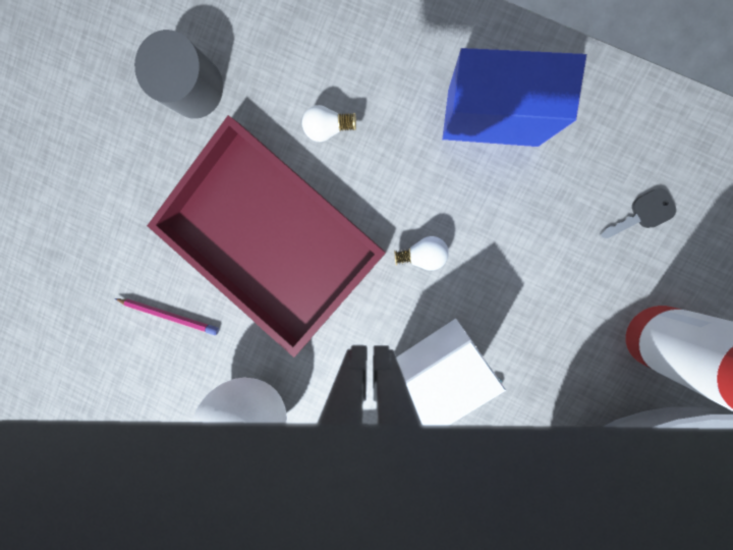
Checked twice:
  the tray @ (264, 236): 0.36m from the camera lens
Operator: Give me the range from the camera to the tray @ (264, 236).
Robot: 0.36m.
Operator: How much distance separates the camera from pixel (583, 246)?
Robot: 0.33m.
